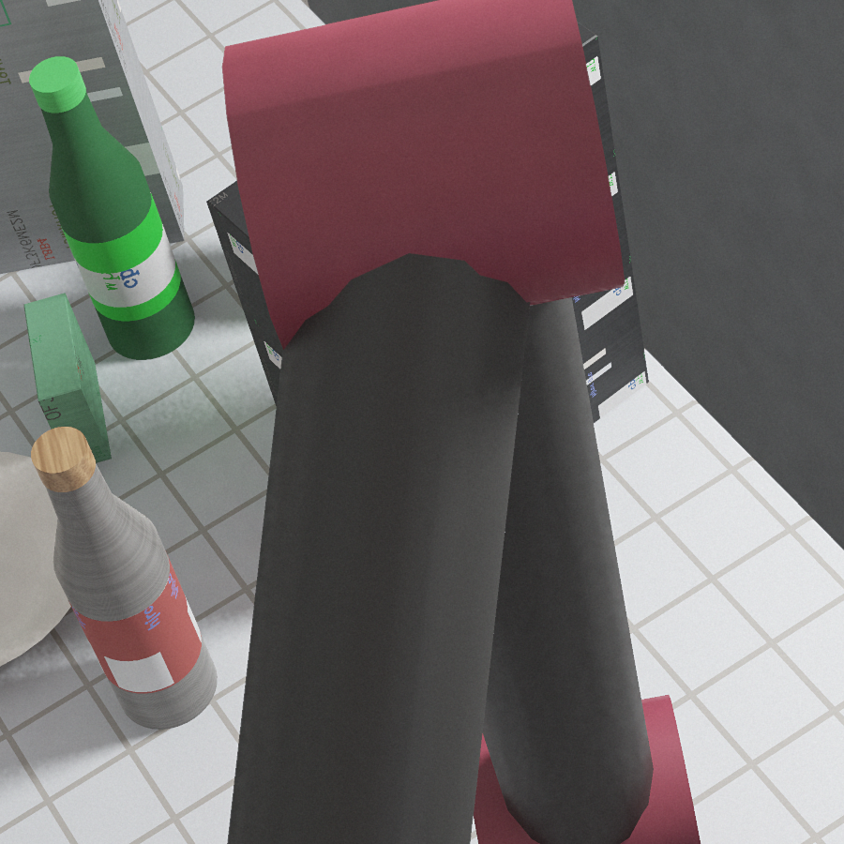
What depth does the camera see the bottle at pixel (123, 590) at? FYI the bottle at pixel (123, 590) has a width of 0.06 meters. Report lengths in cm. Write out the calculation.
Physical span ≈ 6.0 cm (as stated)
Endpoints: (69, 600), (166, 553)
Span in pixels = √((166 - 69)² + (600 - 553)²) = 108 px
Focal length ≈ 2430 px
Depth = focal length · physical span / span in pixels = 2430 · 6.0 / 108 = 135.0 cm
